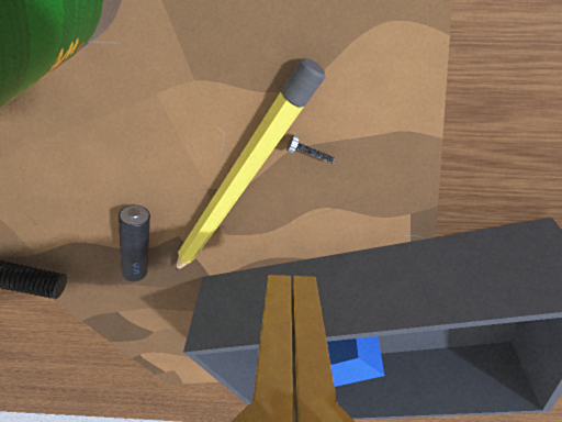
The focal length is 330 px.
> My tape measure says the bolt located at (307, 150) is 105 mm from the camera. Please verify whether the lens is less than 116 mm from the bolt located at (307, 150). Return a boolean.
true
